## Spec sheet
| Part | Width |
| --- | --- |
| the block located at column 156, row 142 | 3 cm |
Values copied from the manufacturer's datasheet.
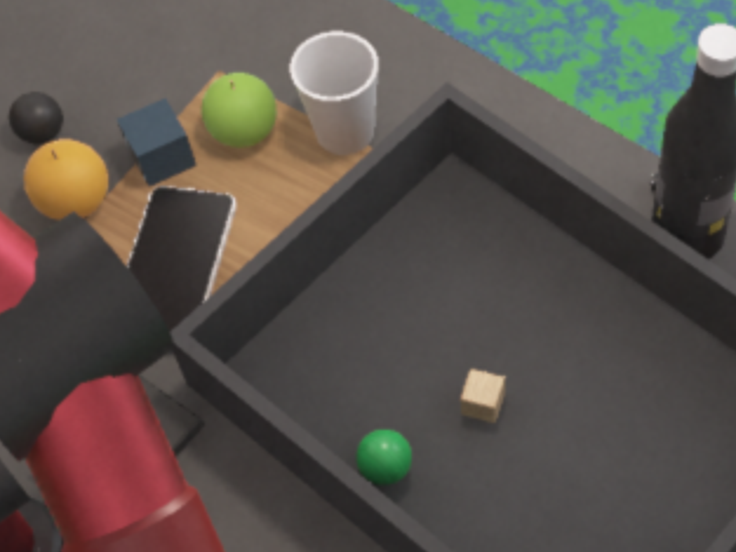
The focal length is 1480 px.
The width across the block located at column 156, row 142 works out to 3 cm.
